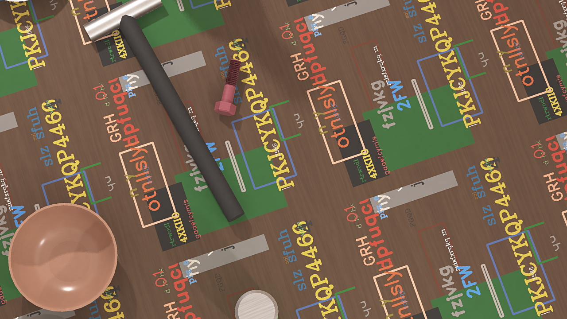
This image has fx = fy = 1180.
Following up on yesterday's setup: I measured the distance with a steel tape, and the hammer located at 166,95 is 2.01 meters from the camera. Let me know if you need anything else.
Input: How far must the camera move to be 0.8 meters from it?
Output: 1.21 meters.
